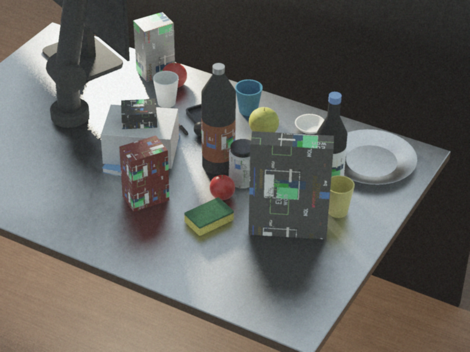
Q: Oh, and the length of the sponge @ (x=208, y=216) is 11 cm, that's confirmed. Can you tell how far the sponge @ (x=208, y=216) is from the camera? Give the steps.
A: True size = 11.0 cm, as given
Opposite edges: (188, 225), (229, 206)
Apparent size = sqrt((229 - 188)**2 + (225 - 206)**2) = 45 px
Focal length ~ 1180 px
Distance = focal length * true size / apparent size = 1180 * 11.0 / 45 = 288.4 cm
